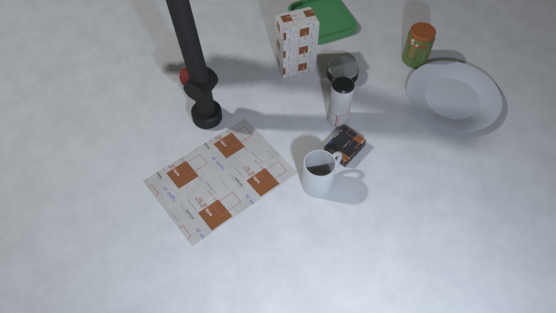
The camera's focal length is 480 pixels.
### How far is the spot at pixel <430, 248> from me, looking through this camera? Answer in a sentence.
The z-distance from the camera to the spot at pixel <430, 248> is 103.9 cm.

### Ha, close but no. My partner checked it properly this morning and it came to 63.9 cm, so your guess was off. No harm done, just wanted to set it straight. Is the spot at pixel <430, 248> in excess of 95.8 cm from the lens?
no

